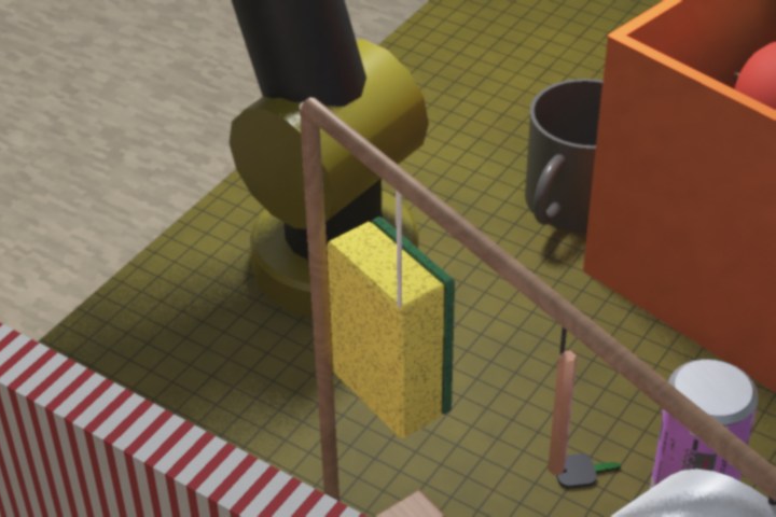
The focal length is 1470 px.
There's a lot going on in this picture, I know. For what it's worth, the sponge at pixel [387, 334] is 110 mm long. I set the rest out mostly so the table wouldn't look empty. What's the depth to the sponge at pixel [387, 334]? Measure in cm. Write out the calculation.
Physical size = 11.0 cm (from the question)
Endpoints: (388, 222), (399, 437)
Apparent size = sqrt((399 - 388)^2 + (437 - 222)^2) = 215 px
Depth = focal length * physical size / apparent size = 1470 * 11.0 / 215 = 75.2 cm
